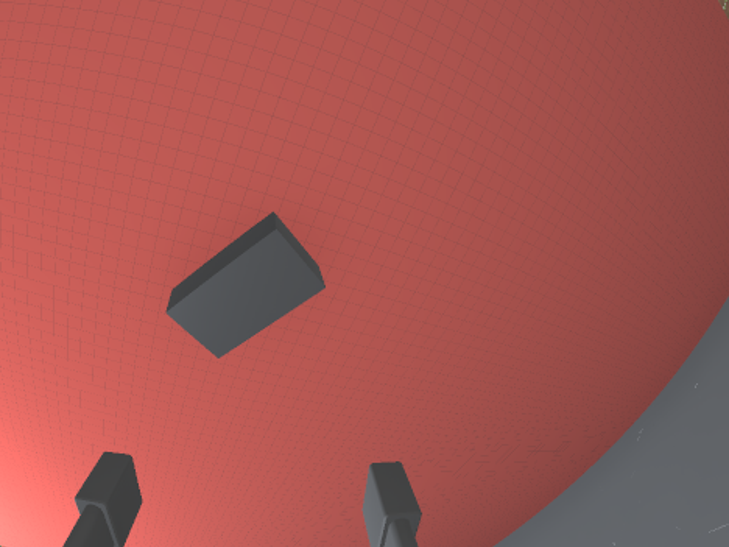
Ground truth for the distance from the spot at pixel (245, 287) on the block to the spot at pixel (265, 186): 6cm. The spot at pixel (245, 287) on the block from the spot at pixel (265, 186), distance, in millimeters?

60

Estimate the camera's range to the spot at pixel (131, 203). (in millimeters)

204

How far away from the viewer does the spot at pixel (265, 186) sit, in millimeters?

223

